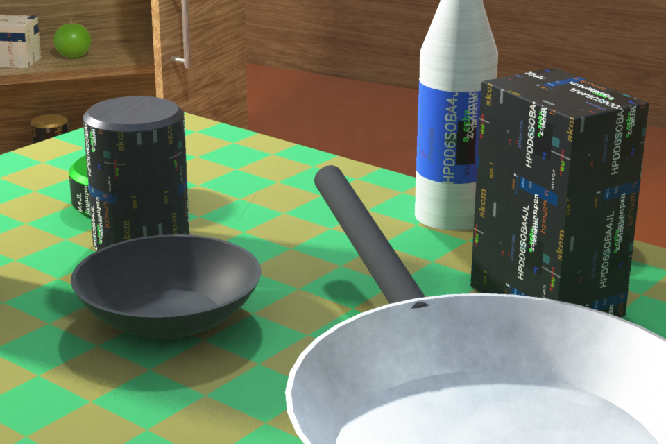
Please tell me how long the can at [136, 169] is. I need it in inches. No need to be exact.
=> 4 inches
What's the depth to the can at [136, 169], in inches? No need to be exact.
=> 35 inches
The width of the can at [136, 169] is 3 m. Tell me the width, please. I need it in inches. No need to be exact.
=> That 3 m doesn't fit this picture. I'd estimate 3 inches.
